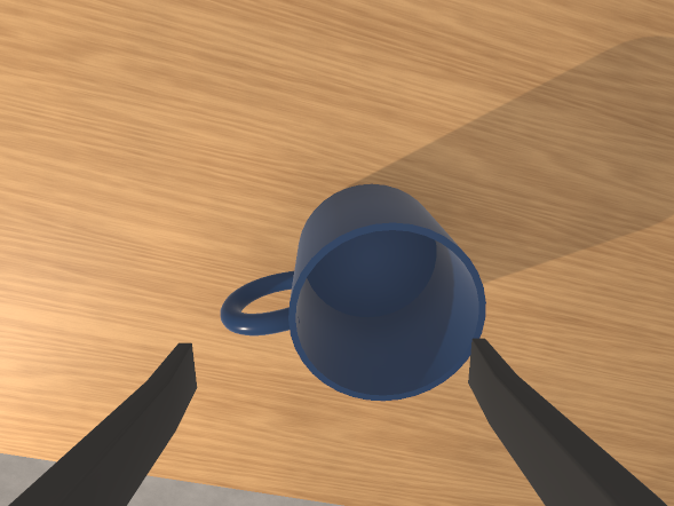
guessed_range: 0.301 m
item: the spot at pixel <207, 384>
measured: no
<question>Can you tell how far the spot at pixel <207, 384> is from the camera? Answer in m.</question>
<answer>0.291</answer>
